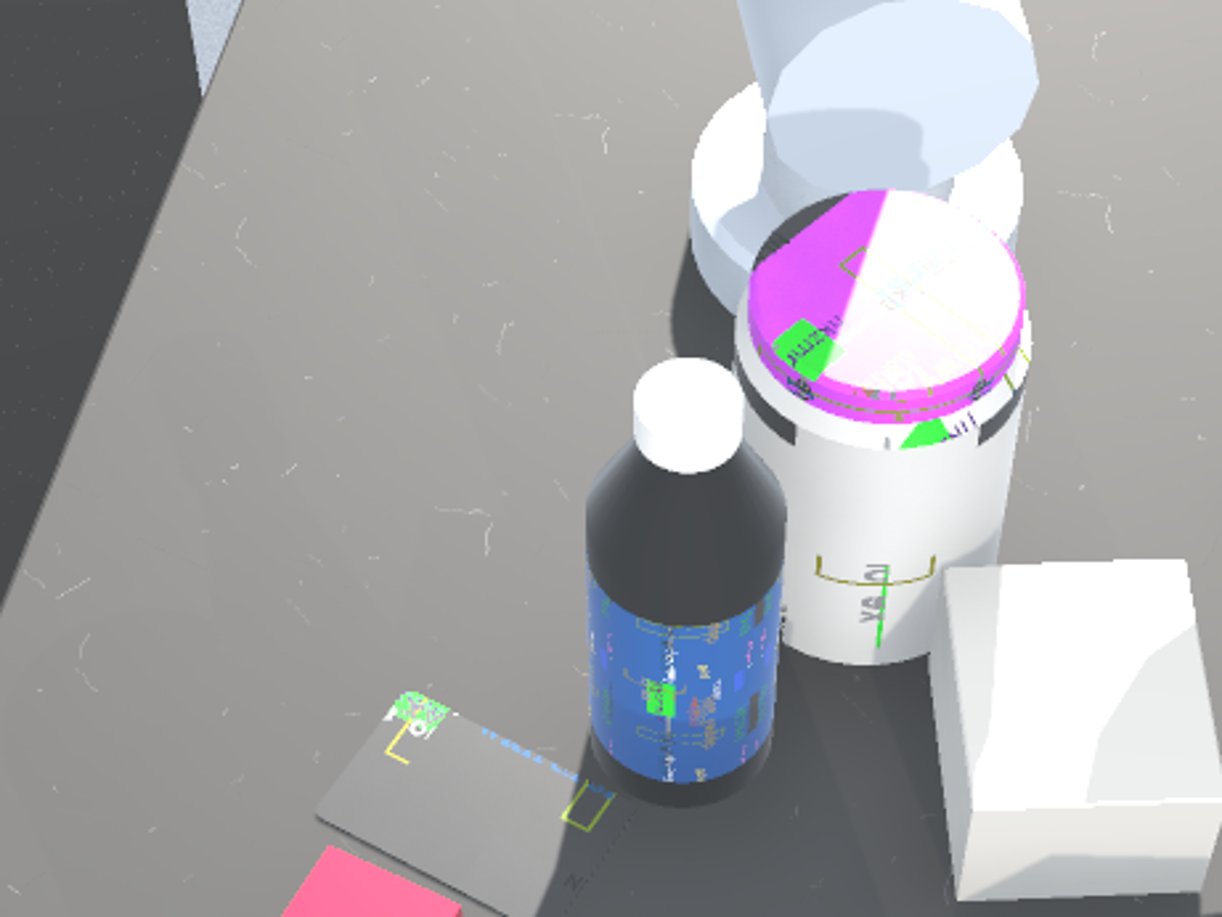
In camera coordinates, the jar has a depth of 88.1 centimeters.
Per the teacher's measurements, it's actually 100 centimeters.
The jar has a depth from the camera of 100 centimeters.
